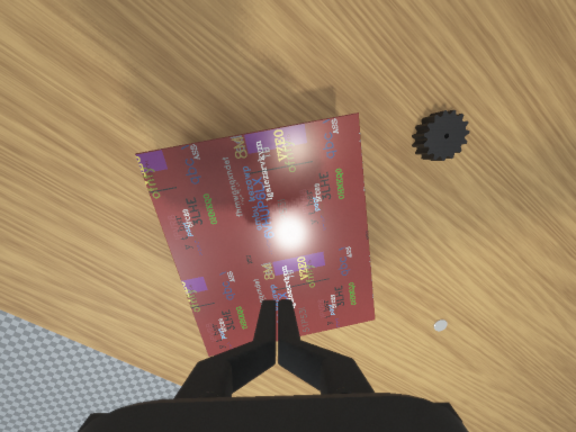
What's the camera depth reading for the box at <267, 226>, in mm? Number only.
189
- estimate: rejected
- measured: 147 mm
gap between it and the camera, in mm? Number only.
147
